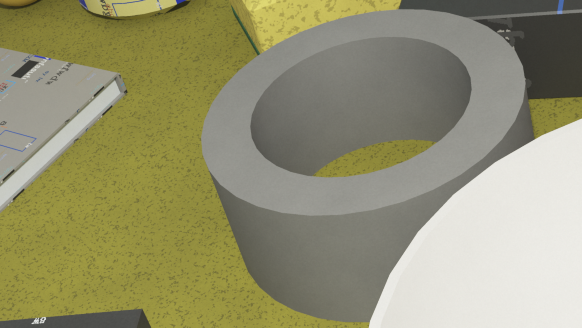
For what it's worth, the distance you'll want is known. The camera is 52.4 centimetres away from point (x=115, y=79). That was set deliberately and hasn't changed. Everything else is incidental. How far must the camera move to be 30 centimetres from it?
22.4 centimetres
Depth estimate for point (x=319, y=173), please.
roughly 45 centimetres
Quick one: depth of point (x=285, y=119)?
roughly 42.9 centimetres
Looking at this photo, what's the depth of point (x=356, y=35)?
roughly 42.8 centimetres
